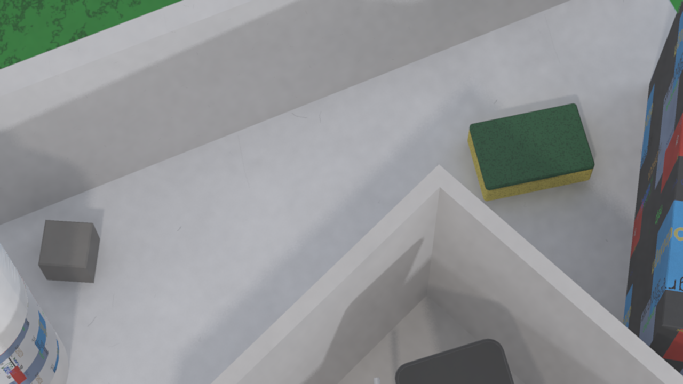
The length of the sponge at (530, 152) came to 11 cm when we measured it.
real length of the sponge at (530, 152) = 11 cm
